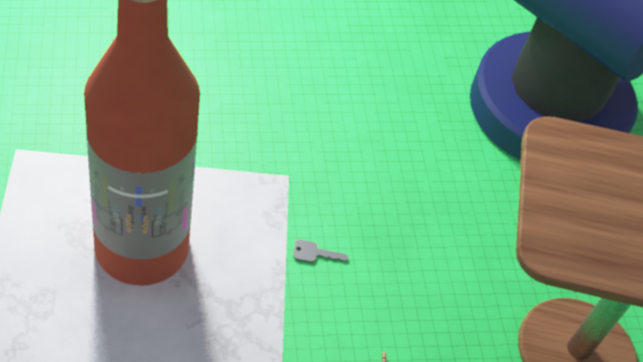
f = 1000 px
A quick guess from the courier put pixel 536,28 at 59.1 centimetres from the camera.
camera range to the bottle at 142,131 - 61.6 centimetres
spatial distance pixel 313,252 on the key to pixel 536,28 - 26.1 centimetres
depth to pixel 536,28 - 84.6 centimetres
